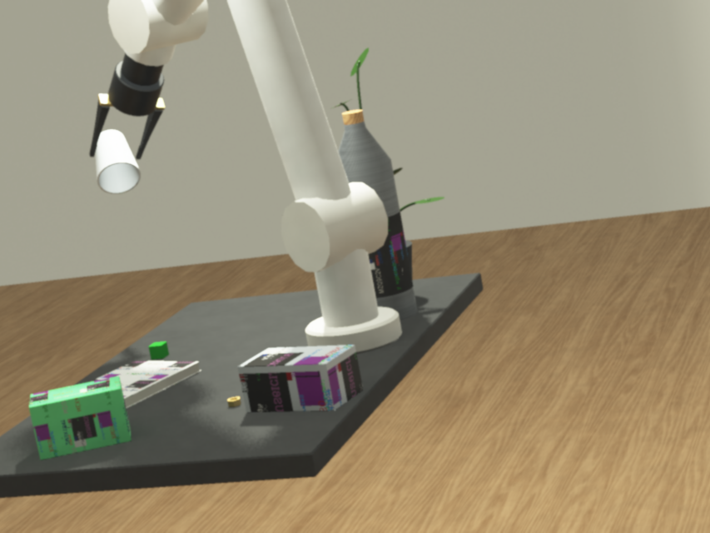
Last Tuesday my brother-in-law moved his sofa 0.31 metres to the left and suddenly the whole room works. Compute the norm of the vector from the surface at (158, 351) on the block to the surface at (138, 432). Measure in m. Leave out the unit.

0.38

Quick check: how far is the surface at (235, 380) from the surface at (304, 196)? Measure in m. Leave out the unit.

0.27

